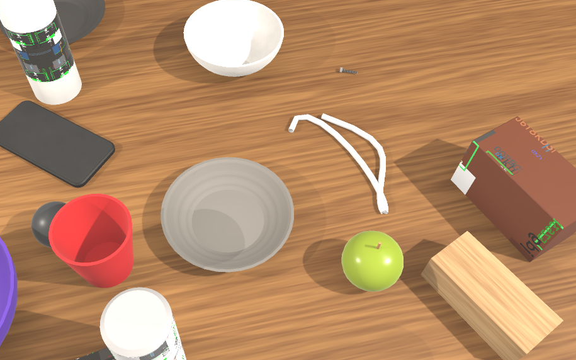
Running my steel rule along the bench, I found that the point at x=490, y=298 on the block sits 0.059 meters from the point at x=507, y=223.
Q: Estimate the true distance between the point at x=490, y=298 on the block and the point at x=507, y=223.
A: 0.059 meters
